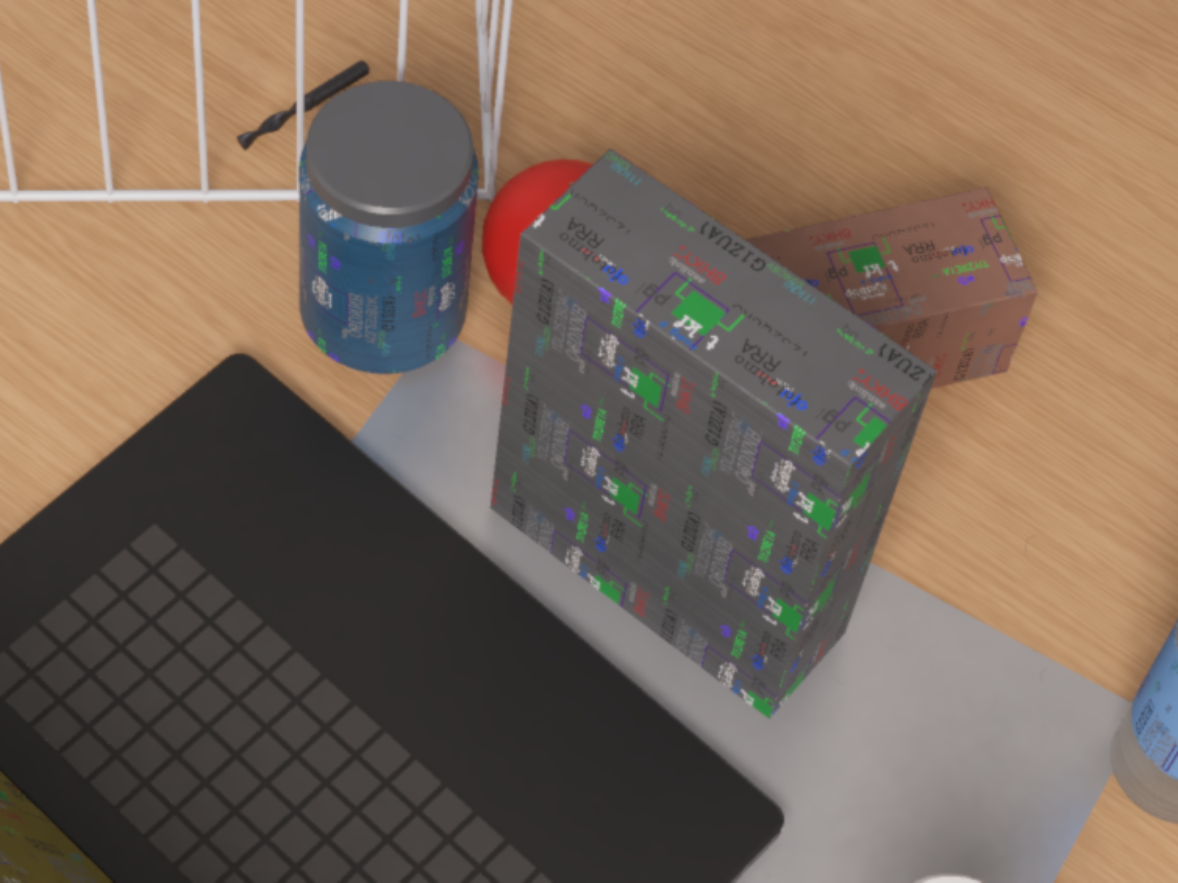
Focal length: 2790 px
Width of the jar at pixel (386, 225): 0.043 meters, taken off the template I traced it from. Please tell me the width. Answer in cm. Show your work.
Physical size: about 4.3 cm (your figure)
There's nothing to calculate: the width is 4.3 cm.
